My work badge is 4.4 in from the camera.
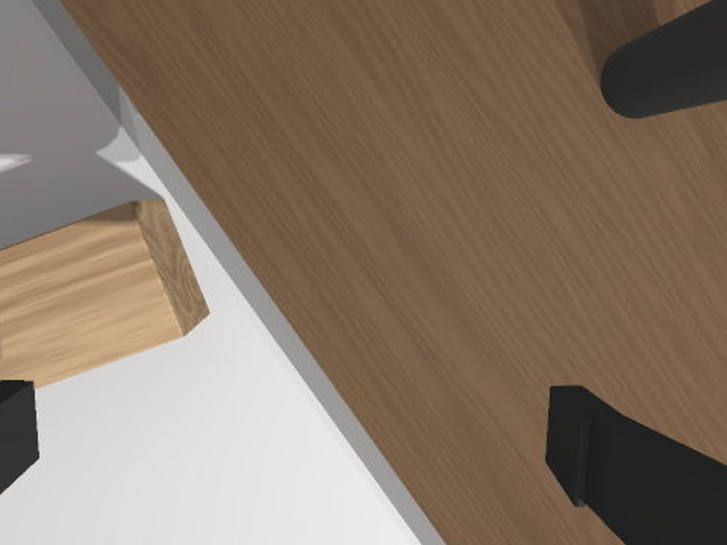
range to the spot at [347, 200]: 30.7 in.
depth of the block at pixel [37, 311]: 5.8 in.
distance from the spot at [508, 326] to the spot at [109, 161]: 27.2 in.
